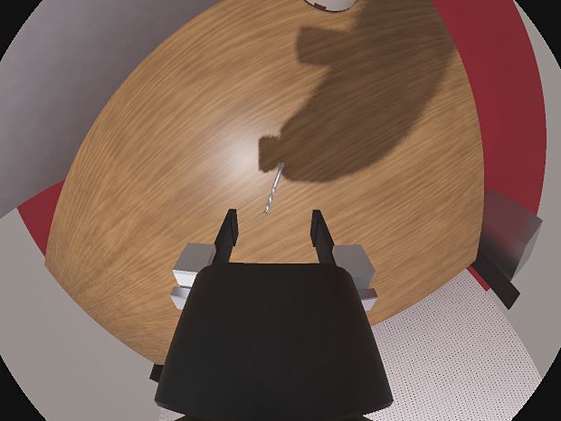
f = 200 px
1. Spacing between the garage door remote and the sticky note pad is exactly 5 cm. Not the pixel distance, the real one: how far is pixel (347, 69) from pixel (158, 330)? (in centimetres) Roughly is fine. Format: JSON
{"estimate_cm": 67}
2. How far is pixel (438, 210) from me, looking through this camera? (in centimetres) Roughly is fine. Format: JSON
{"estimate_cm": 25}
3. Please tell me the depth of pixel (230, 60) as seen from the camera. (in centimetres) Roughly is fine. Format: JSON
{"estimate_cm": 16}
